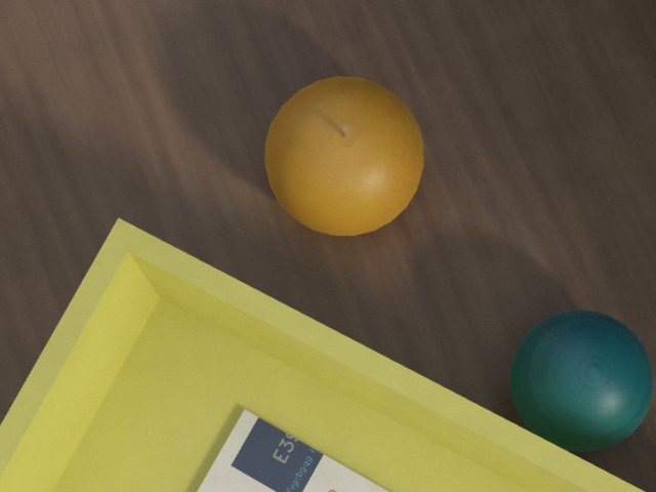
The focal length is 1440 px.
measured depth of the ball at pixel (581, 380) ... 64.6 cm
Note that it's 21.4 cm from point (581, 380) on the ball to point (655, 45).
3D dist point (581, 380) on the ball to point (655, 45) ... 21.4 cm
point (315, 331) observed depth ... 63.4 cm
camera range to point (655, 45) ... 79.6 cm
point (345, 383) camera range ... 70.2 cm
